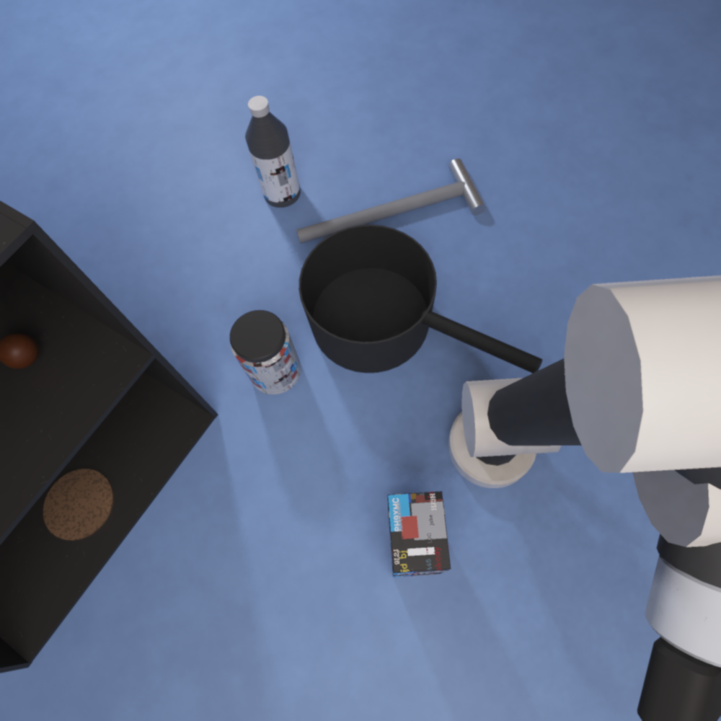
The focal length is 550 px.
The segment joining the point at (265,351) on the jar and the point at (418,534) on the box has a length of 12.1 inches.
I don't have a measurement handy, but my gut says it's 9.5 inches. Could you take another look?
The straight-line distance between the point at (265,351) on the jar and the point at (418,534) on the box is 12.1 inches.
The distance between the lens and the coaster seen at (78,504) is 30.9 inches.
